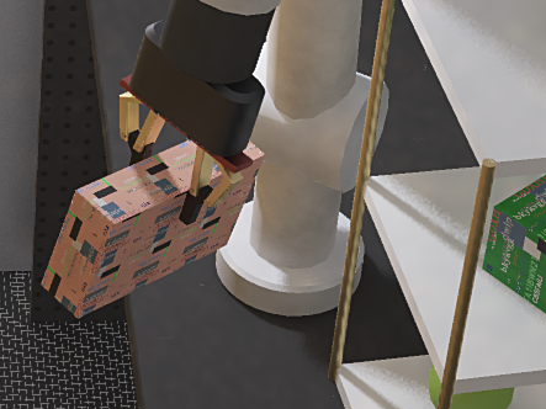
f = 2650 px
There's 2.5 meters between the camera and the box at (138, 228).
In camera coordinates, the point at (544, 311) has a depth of 2.61 meters.
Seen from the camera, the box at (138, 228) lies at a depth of 2.5 meters.
